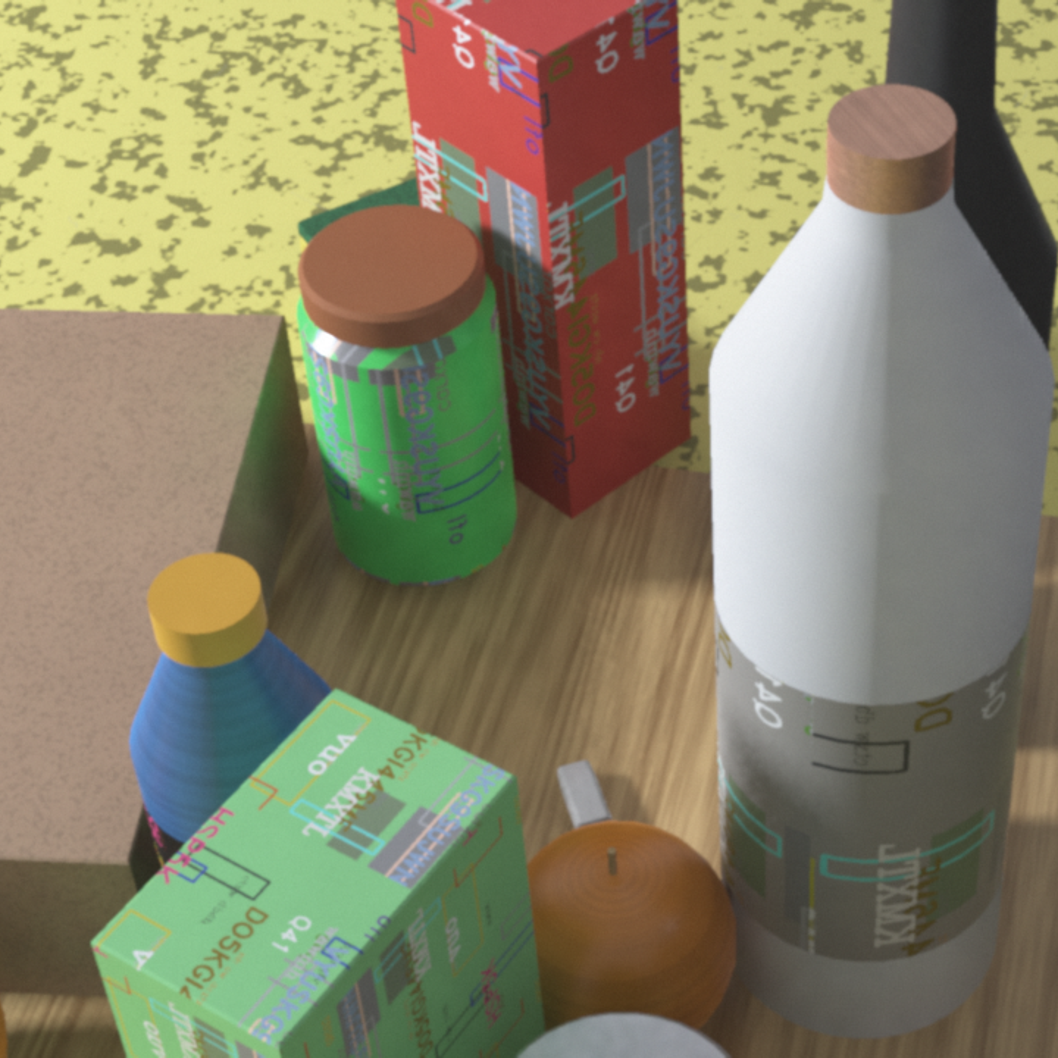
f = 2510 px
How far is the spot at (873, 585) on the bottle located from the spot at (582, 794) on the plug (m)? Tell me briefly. About 0.23 m apart.
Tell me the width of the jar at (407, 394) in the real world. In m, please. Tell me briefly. Somewhere near 0.066 m.
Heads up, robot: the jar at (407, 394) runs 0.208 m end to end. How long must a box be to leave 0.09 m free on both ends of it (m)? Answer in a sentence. That comes to 0.388 m.
